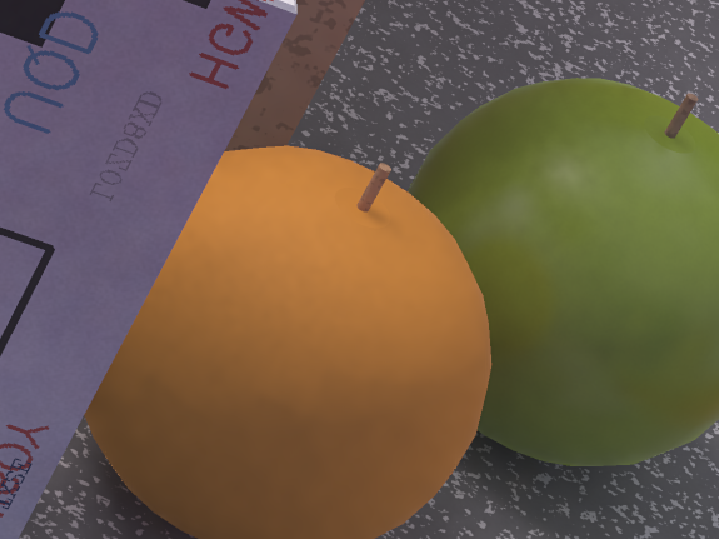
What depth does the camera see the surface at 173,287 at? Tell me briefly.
It's roughly 31.5 in from the lens.
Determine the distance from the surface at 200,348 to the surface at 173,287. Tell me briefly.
roughly 0.5 in
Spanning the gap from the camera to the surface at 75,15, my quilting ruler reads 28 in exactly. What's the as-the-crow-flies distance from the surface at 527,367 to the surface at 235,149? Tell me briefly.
3.2 in
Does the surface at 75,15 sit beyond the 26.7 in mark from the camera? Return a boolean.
true
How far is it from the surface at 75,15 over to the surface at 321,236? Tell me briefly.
It comes to 6.8 in.
